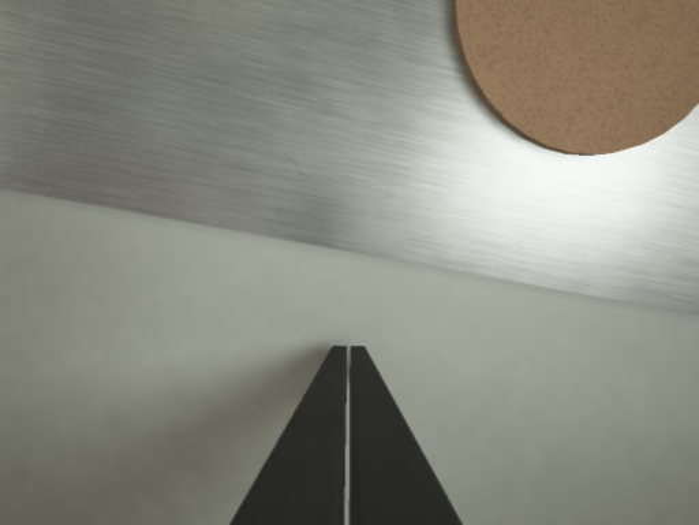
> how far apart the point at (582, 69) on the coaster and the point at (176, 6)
Approximately 0.134 m.
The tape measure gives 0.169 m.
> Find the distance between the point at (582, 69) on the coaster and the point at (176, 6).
0.169 m.
